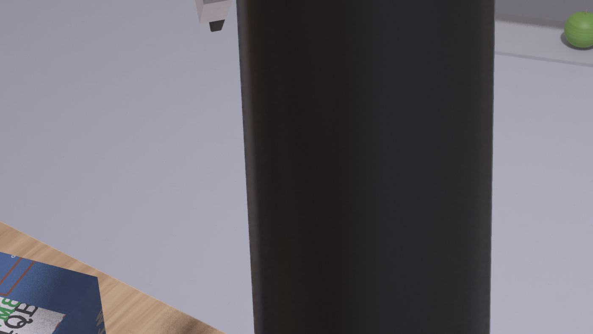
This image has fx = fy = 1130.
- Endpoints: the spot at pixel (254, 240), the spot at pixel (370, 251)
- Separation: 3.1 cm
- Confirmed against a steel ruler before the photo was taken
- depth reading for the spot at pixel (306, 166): 22 cm.
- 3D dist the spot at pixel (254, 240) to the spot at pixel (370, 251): 3.1 cm.
